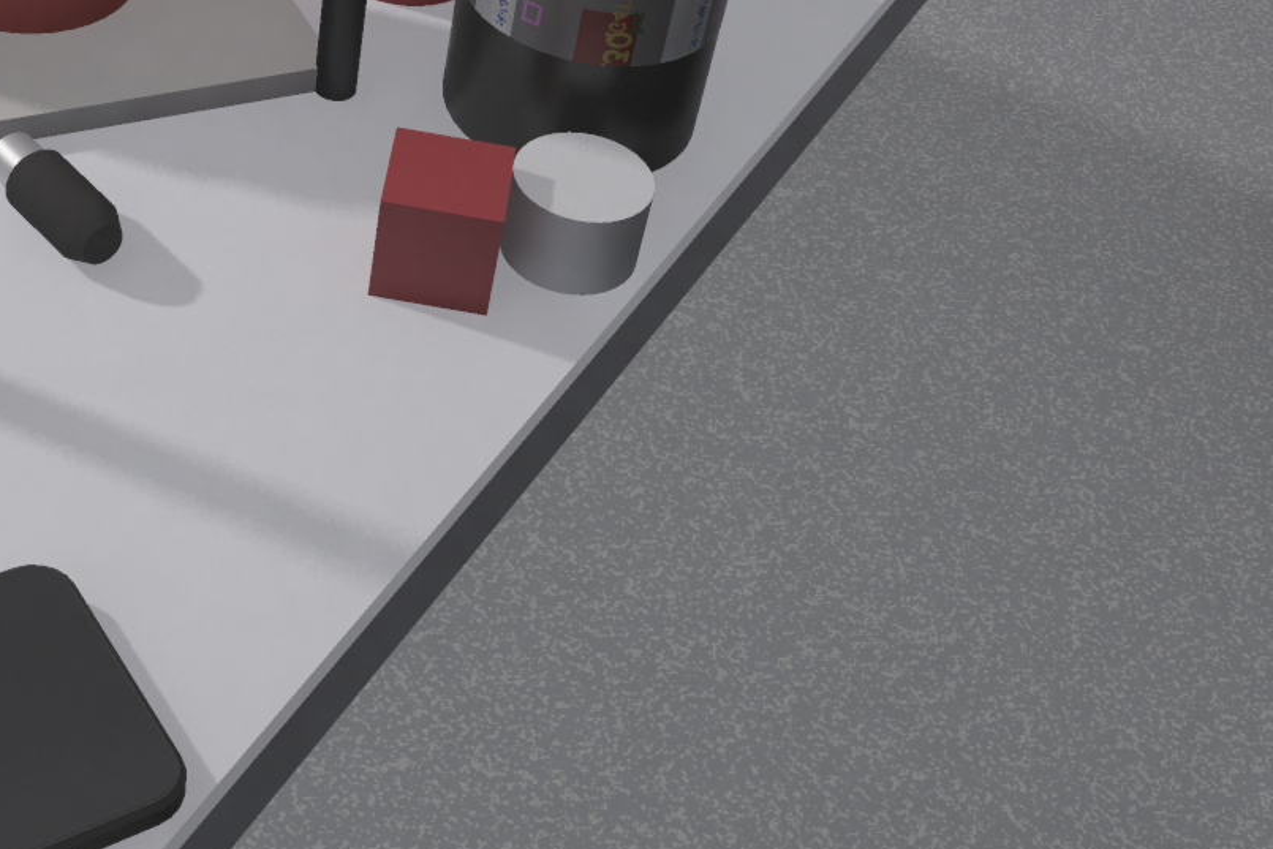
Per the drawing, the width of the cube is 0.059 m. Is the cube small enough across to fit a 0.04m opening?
no
